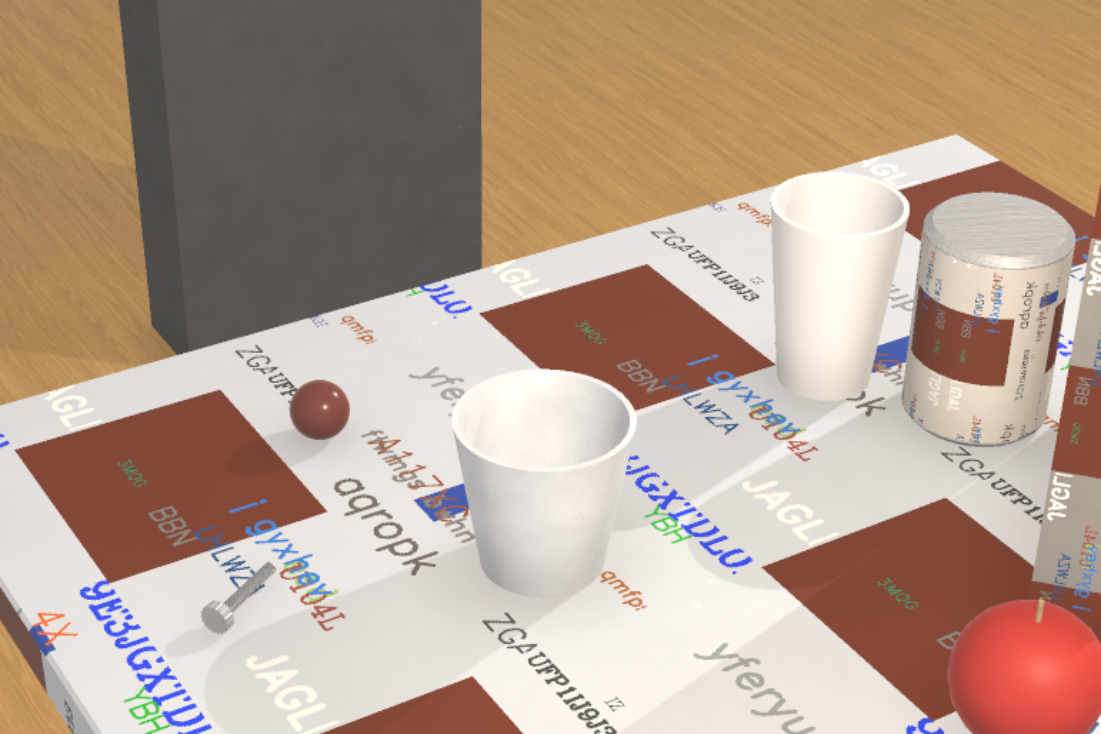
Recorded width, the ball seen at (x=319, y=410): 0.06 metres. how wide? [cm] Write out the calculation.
True size = 6.0 cm (your figure)
Answer: 6.0 cm
